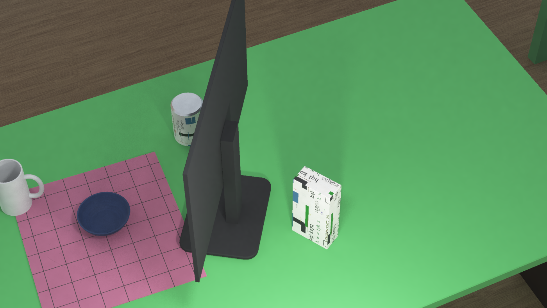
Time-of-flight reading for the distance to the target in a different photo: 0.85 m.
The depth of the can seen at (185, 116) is 2.27 m.
